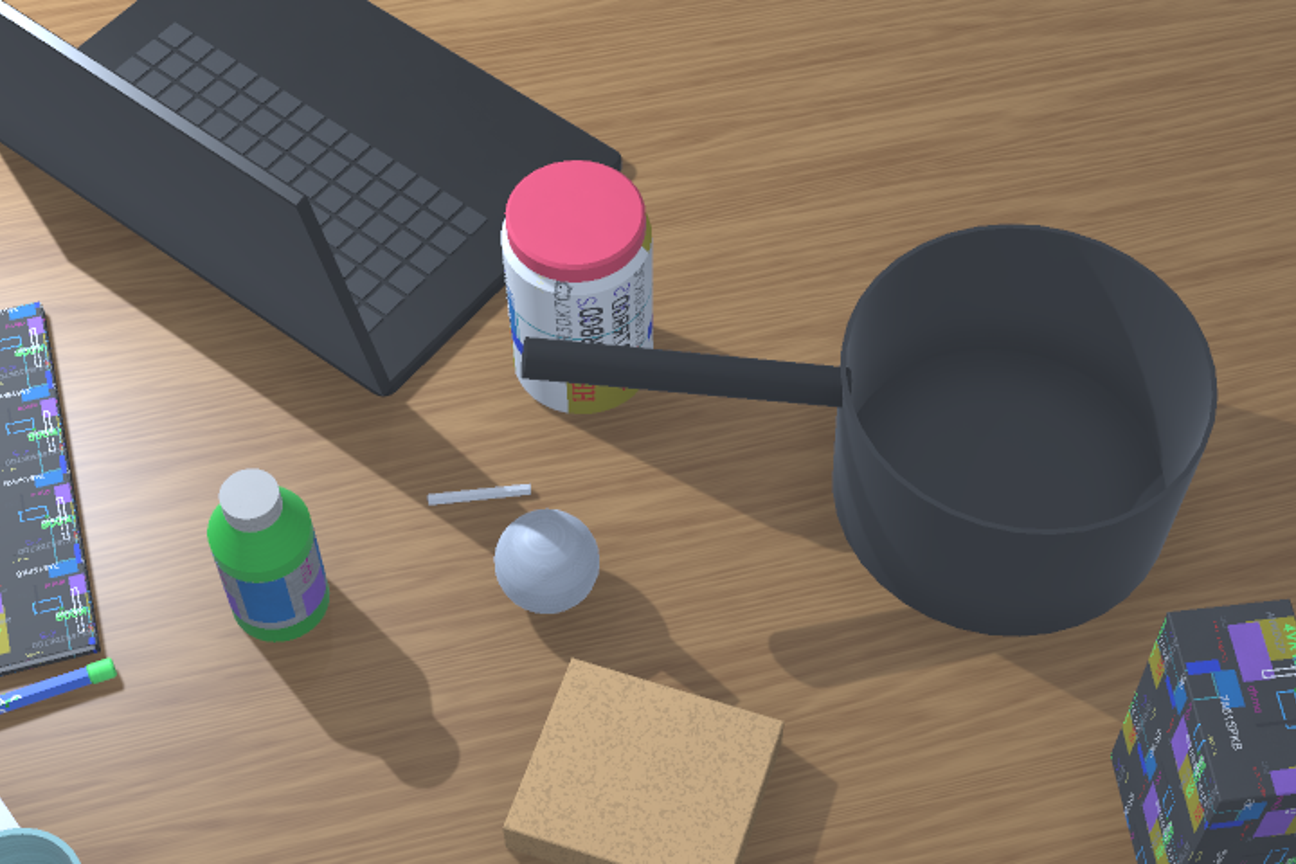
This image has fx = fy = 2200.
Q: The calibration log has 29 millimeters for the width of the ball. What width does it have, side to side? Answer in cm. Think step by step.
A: Physical span = 2.9 cm, as given
Answer: 2.9 cm
